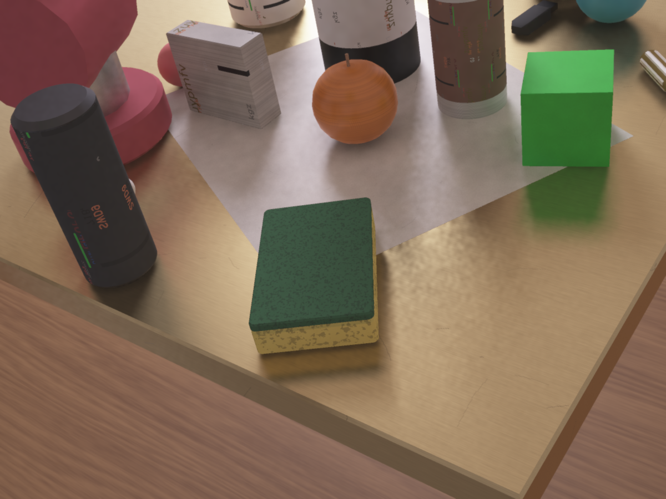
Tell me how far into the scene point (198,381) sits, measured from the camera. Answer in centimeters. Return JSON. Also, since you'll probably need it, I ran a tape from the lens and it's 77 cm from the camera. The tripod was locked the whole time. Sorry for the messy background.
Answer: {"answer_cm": 77}
